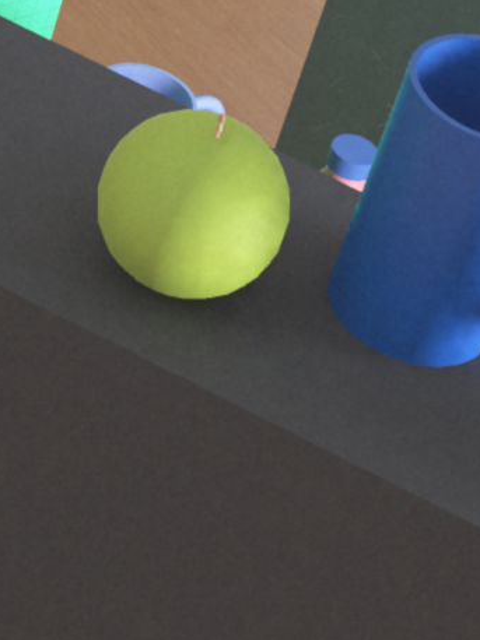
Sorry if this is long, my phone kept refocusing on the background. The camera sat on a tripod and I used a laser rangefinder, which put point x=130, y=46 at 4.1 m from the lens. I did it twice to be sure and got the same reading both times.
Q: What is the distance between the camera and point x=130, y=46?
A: 4.1 m
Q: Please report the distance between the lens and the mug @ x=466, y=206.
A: 1.3 m
